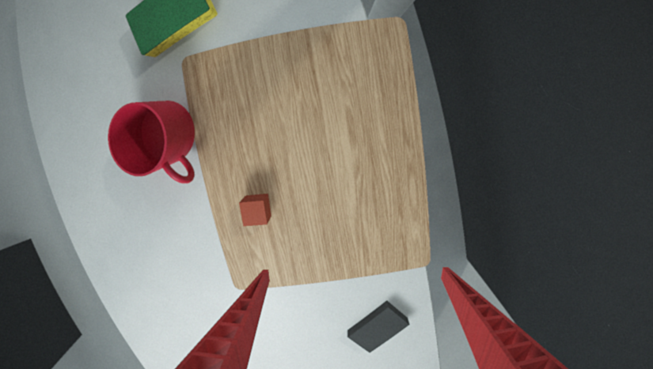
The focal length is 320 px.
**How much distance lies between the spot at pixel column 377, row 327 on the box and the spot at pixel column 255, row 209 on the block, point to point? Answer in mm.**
264

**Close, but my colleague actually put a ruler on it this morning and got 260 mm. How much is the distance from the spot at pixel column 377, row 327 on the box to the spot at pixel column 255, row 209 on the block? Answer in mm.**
260

